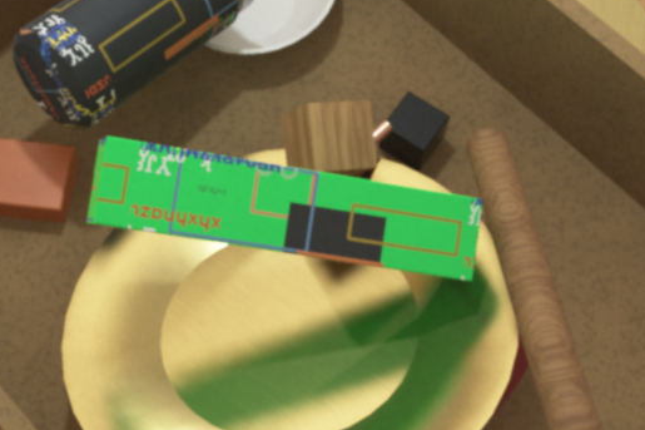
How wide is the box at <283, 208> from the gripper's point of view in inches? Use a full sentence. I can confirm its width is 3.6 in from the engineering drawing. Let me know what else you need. The physical width of the box at <283, 208> comes out to 3.6 in.
